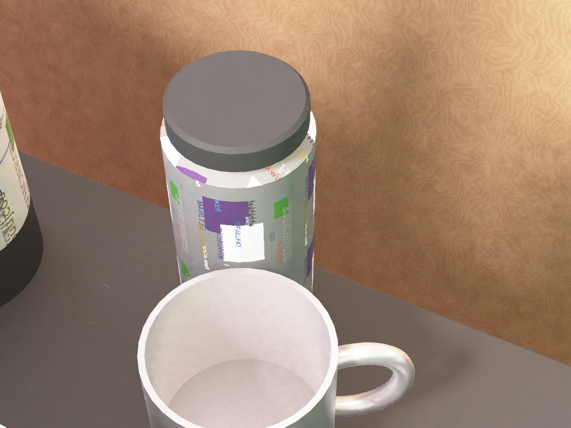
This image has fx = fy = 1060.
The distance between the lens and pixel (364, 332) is 0.56 m.
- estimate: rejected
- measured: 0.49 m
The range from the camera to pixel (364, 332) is 0.49 m.
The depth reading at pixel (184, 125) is 0.39 m.
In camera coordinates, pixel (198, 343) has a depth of 0.46 m.
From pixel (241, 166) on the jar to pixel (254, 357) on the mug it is 0.12 m.
